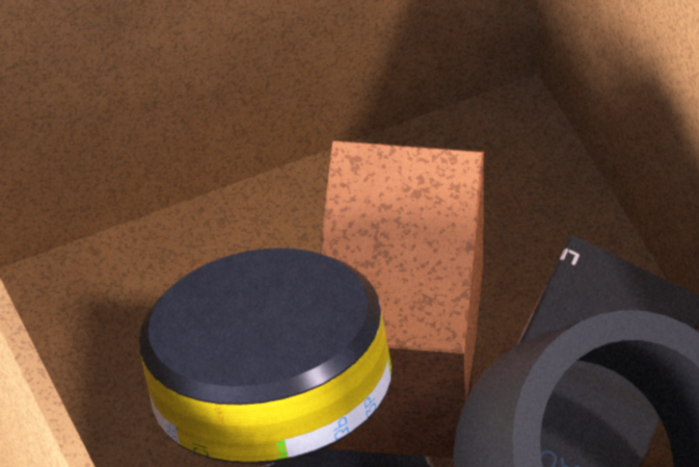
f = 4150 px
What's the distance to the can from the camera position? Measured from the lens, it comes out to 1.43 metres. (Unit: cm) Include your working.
Depth = 143.0 cm, as given
So the depth is 143.0 cm.
